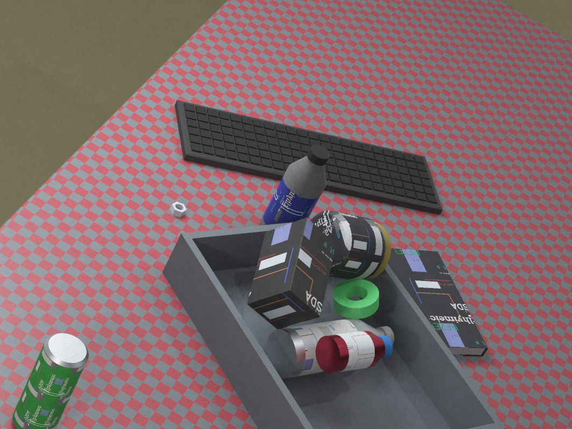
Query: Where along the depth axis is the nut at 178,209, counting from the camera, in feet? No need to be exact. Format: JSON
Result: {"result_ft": 8}
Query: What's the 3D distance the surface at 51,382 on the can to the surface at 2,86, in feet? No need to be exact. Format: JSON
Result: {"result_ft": 7}
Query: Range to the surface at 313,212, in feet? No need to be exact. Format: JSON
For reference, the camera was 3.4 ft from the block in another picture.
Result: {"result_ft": 8}
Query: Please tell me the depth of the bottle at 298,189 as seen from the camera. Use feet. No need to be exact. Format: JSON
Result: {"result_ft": 8}
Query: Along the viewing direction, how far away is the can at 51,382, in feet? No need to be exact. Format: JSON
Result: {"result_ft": 6}
